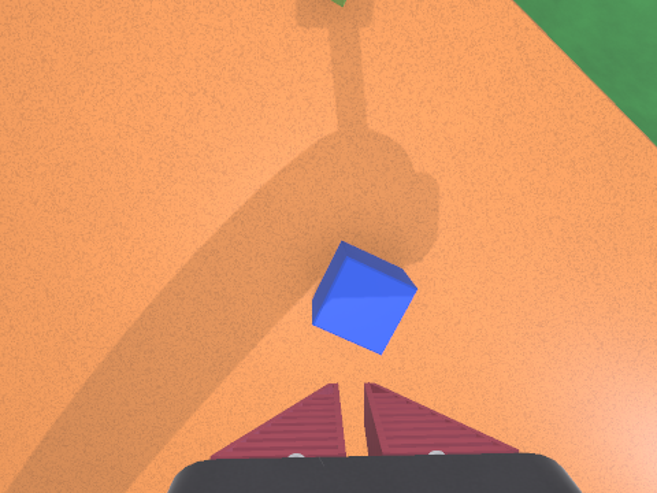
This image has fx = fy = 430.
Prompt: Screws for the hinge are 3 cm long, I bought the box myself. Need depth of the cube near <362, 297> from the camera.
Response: 26.6 cm

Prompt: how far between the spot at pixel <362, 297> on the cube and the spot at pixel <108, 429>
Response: 23.7 cm

